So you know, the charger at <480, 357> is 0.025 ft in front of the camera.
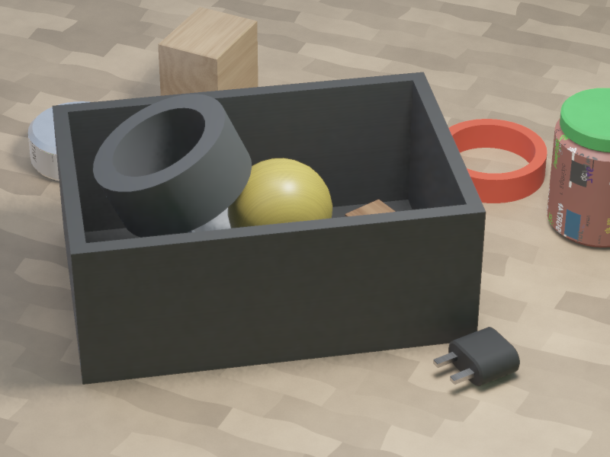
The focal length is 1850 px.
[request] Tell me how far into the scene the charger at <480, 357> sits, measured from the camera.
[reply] I think there's been a mix-up: it looks like 4.5 ft, not 0.025 ft.
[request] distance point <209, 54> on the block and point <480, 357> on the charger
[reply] Around 1.3 ft
